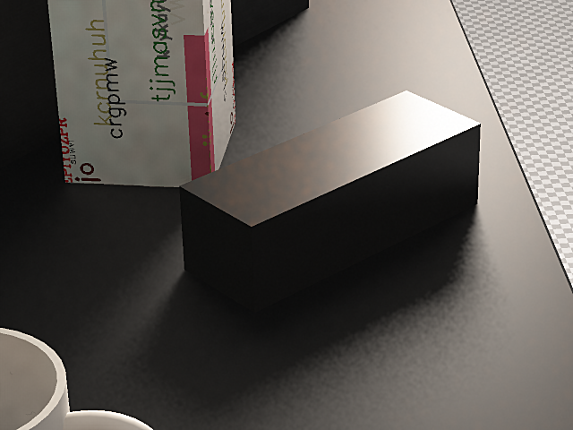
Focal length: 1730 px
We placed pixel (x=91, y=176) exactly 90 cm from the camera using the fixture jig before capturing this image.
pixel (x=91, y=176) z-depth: 90 cm.
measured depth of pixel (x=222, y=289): 81 cm.
